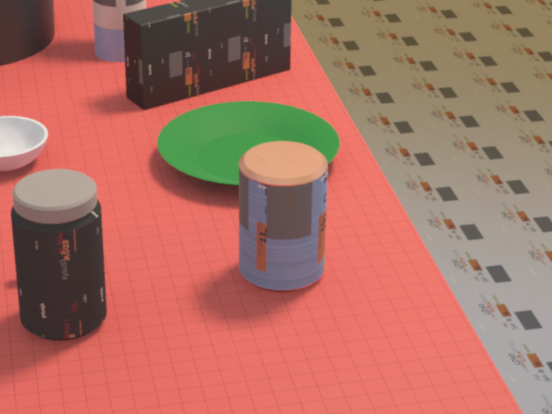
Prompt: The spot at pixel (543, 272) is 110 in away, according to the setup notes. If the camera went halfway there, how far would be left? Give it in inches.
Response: 55 in

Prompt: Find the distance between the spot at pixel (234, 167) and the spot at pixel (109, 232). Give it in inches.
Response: approx. 6.3 in

